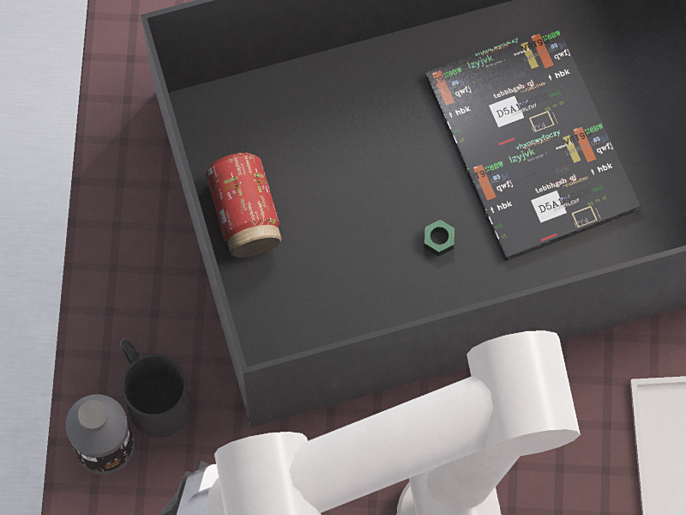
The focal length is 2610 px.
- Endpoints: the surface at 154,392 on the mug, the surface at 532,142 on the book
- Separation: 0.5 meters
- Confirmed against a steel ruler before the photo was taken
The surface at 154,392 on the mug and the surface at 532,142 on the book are 0.5 meters apart.
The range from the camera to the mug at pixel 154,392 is 2.8 meters.
